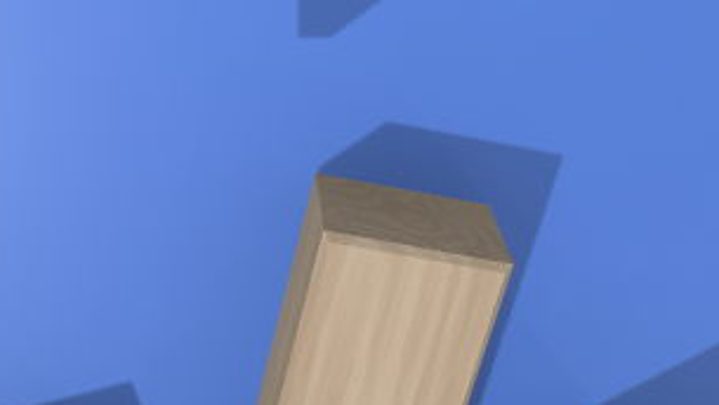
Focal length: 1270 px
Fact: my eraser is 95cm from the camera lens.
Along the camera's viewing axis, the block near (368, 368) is 19.6cm out.
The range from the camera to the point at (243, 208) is 20.6cm.
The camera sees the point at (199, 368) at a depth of 21.9cm.
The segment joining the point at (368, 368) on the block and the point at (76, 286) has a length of 5.1cm.
